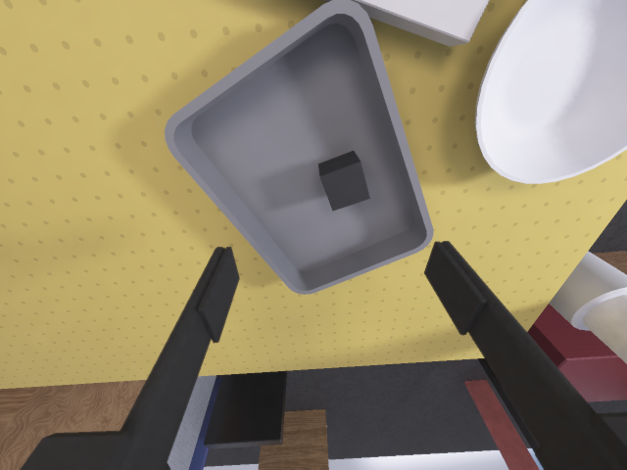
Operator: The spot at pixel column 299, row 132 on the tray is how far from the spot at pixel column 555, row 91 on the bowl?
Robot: 200mm.
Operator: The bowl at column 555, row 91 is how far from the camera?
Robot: 180mm.
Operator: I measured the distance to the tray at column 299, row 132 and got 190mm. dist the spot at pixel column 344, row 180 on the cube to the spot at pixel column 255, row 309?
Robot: 223mm.
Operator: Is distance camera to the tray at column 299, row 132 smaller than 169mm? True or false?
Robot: False.
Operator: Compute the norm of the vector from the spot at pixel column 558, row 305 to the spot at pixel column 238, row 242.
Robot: 449mm.
